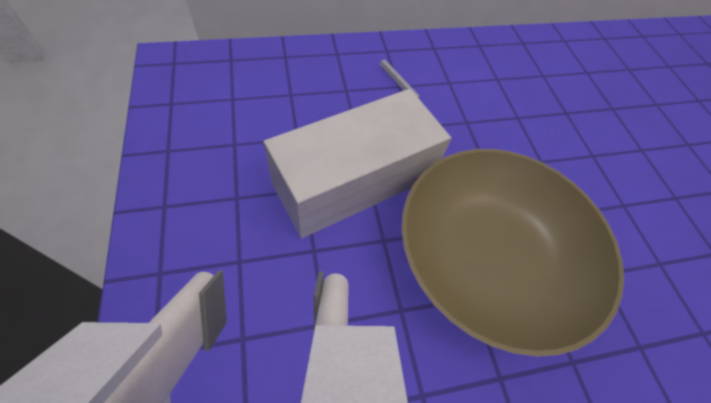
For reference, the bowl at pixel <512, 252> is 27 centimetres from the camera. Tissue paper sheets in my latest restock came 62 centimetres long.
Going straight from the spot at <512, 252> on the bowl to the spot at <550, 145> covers 12 centimetres.
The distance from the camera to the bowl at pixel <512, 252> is 27 centimetres.
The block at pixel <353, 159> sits 24 centimetres from the camera.
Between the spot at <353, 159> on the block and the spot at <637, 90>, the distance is 33 centimetres.
